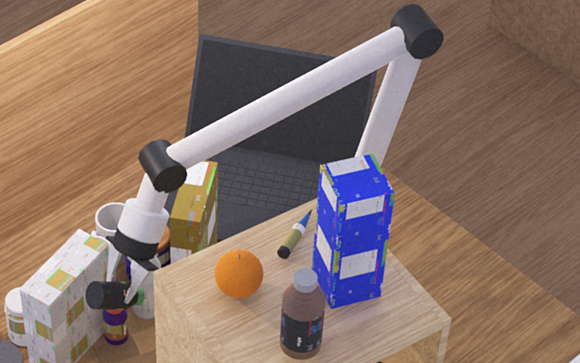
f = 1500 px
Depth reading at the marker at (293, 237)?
211 cm
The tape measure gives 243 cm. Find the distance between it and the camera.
243 cm
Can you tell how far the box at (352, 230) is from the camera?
223 cm
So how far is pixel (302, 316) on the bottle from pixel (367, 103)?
120 cm
